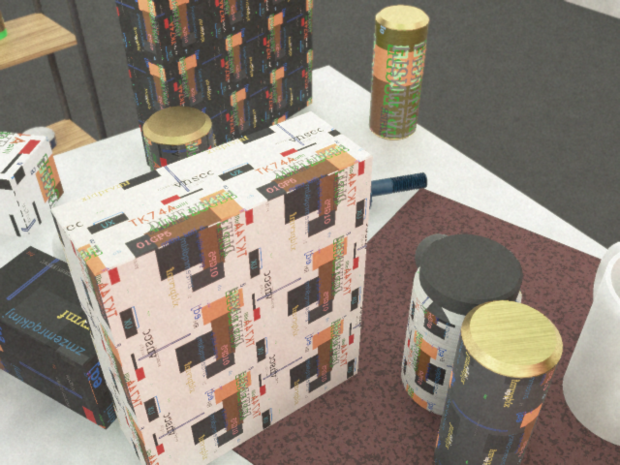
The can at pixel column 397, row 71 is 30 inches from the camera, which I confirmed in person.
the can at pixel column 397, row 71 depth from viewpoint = 30 inches
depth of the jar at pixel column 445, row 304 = 17.9 inches
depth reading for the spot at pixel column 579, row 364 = 20.1 inches
